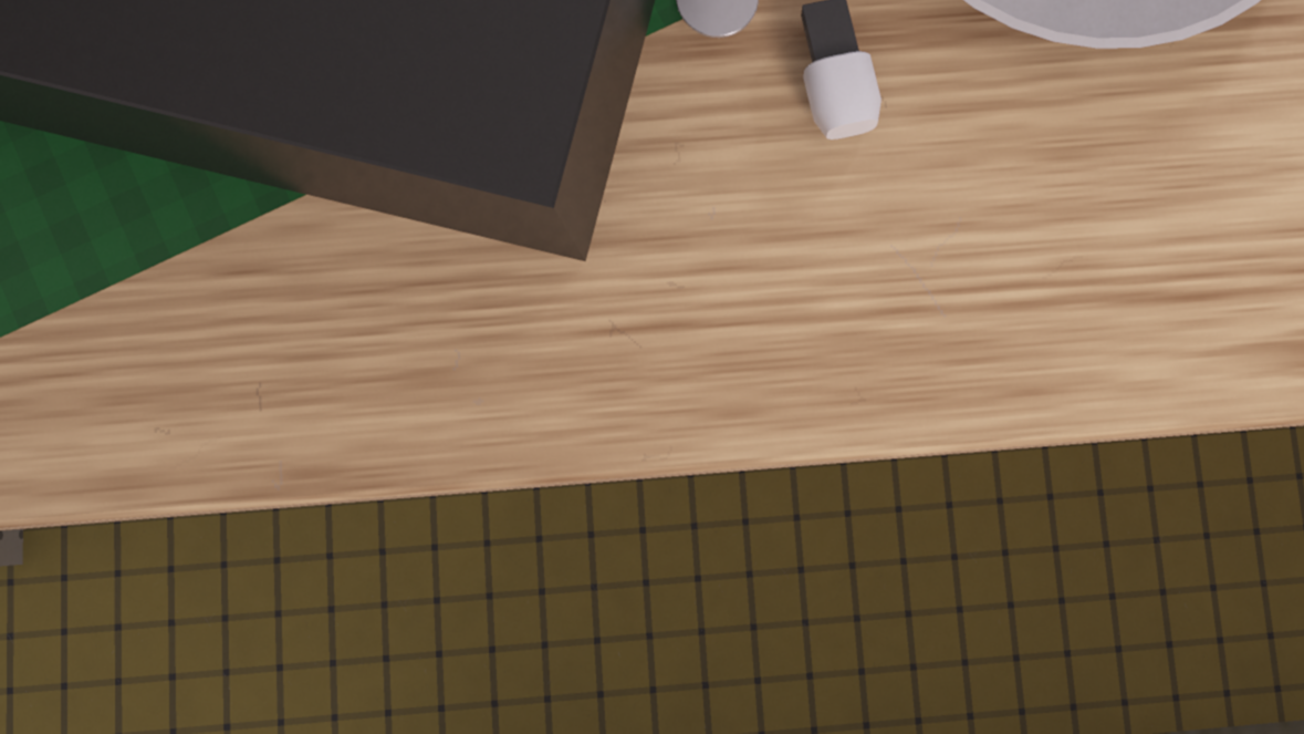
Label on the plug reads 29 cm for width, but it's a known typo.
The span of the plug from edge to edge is 2 cm.
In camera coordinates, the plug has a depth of 38.1 cm.
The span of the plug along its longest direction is 4 cm.
